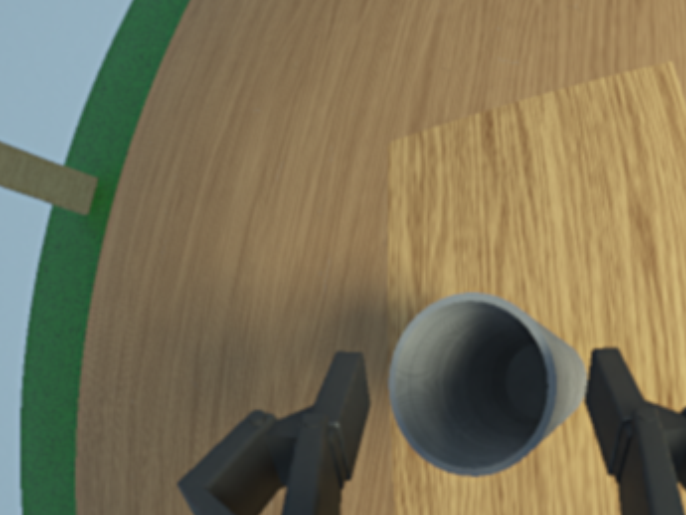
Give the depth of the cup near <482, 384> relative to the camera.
The depth is 8.7 inches.
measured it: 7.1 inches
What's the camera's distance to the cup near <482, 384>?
7.1 inches, as you mentioned.
